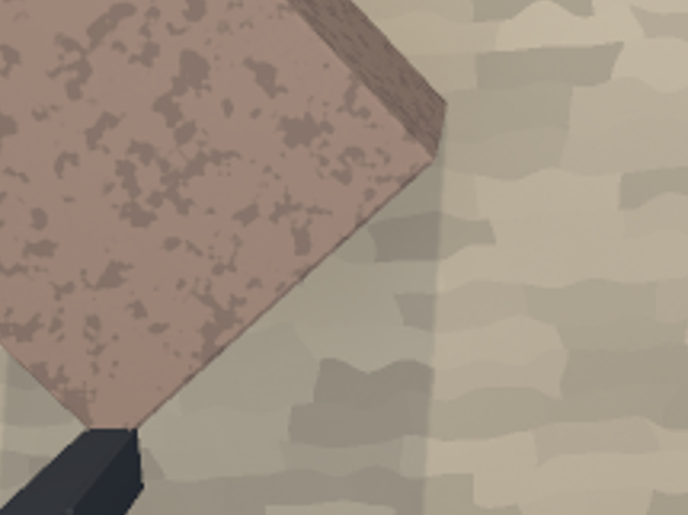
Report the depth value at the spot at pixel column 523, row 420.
Roughly 222 millimetres

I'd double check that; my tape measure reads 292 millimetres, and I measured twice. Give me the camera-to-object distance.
292 millimetres

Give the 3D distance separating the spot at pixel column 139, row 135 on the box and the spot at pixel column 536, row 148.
Roughly 127 millimetres

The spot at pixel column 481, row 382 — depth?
Roughly 290 millimetres

